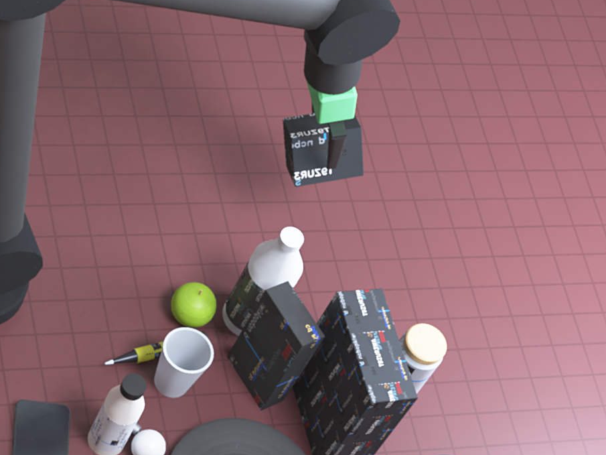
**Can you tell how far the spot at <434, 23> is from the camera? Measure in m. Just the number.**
2.99

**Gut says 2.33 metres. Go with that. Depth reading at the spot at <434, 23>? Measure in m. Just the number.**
2.99

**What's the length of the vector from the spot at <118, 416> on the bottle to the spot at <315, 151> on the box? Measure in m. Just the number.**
0.44

